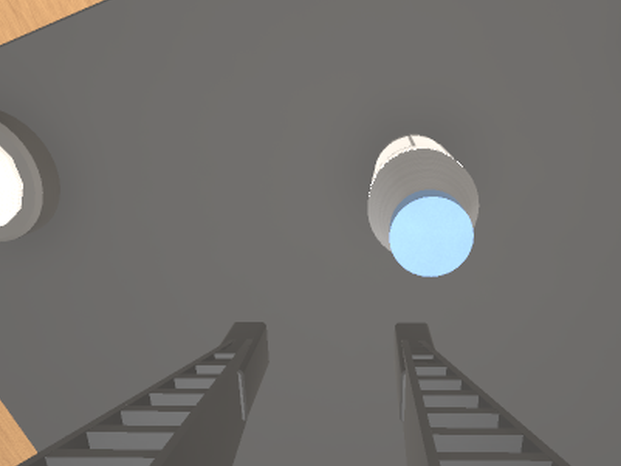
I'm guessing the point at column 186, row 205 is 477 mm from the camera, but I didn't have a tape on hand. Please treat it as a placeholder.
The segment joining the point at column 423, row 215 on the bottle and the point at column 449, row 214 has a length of 9 mm.
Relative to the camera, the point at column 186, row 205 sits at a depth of 332 mm.
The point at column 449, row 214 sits 154 mm from the camera.
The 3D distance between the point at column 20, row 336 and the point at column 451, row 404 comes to 406 mm.
